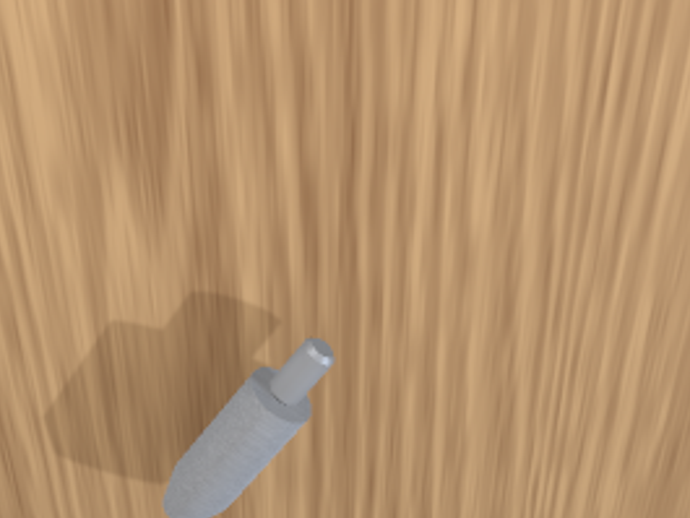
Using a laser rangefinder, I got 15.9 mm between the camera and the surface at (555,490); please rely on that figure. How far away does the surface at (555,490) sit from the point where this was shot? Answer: I think there's been a mix-up: it looks like 15.9 cm, not 15.9 mm.
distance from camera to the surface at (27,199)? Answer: 14.1 cm.
